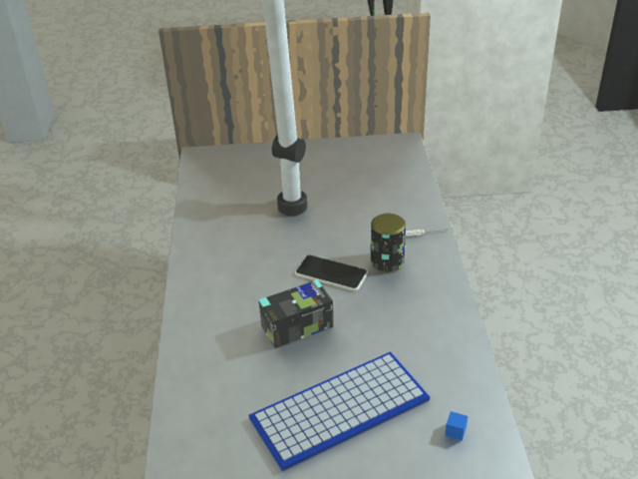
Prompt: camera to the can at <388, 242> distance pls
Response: around 1.69 m

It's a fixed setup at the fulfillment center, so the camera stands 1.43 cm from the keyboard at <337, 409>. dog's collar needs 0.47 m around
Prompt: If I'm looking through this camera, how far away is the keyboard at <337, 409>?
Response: That 1.43 cm doesn't fit this picture. I'd estimate 1.43 m.

